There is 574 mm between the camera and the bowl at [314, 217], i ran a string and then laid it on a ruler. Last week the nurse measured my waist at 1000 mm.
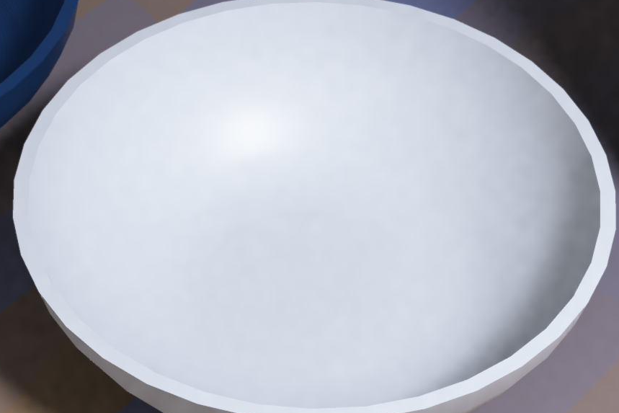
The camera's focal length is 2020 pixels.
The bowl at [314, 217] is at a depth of 574 mm.
